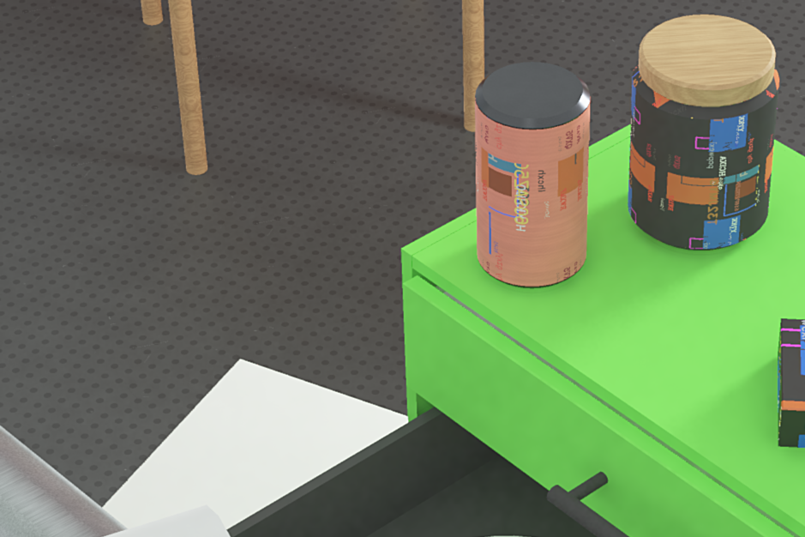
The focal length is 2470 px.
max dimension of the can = 13 cm
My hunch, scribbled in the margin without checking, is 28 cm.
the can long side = 13 cm
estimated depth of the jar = 144 cm
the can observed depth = 141 cm
